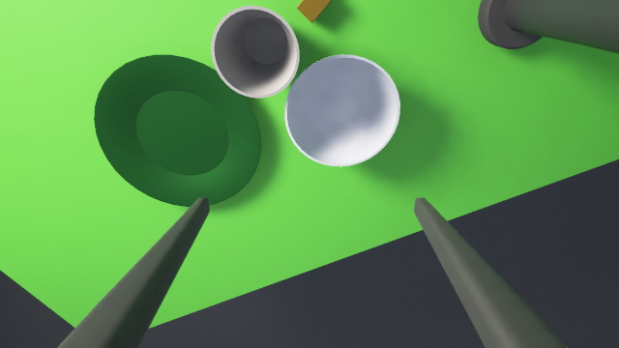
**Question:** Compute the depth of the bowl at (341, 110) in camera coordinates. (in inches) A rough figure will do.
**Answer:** 18 inches

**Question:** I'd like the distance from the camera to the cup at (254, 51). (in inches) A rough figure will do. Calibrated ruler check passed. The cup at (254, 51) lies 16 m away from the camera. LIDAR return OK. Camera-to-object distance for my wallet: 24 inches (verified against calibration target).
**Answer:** 16 m can't be right. It looks like about 16 inches.

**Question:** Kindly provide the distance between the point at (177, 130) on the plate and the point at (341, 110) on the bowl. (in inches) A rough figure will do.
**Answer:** 9 inches

